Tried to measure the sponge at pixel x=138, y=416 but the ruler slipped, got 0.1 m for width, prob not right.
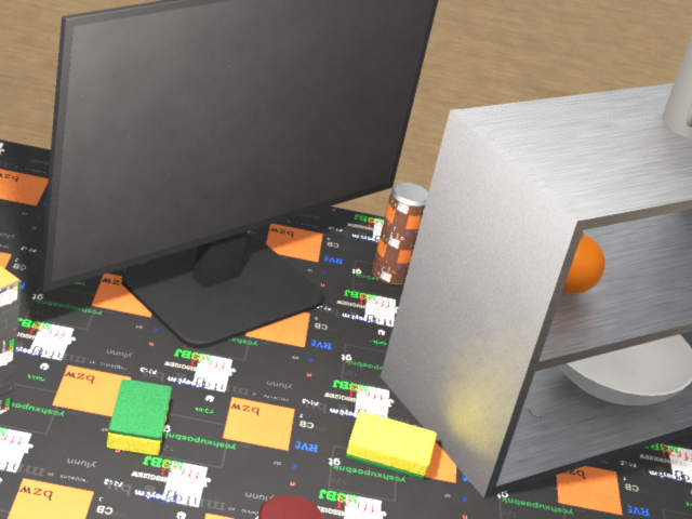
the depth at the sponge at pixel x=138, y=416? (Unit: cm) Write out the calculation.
True span: about 5.6 cm
Edges: (114, 412), (165, 422)
Apparent span = sqrt((165 - 114)^2 + (422 - 412)^2) = 52 px
Focal length: about 1380 px
Depth = focal length * true span / apparent span = 1380 * 5.6 / 52 = 148.6 cm
